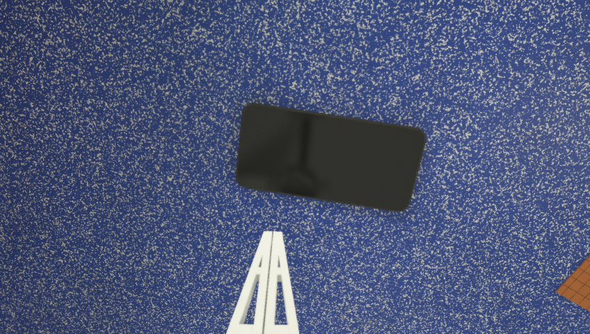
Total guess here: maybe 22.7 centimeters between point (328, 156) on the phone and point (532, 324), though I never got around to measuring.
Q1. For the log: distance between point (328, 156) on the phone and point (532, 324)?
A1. Around 24.3 centimeters.

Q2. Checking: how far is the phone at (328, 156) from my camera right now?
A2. About 20.4 centimeters.

